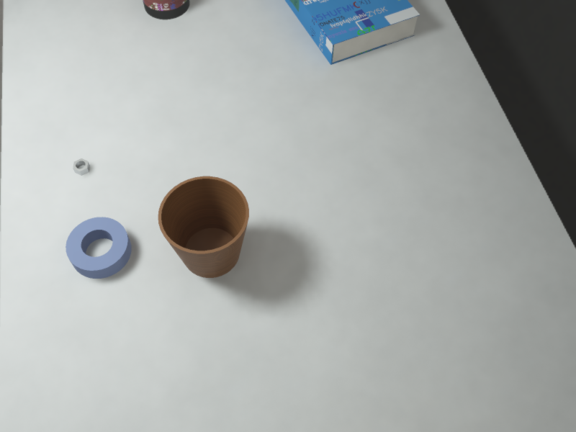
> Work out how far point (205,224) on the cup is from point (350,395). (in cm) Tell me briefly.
It comes to 23 cm.
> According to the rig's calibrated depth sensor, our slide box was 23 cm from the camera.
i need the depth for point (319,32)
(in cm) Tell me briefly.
79.3 cm.
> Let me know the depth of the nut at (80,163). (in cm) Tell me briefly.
Roughly 70.7 cm from the viewpoint.
